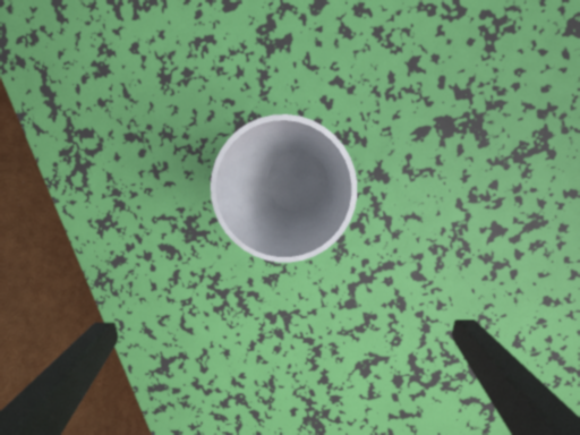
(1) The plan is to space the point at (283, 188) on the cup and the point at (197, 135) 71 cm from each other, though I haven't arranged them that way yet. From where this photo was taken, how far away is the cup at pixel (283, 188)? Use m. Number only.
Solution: 0.291
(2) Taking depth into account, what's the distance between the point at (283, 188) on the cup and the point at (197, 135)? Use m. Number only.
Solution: 0.092
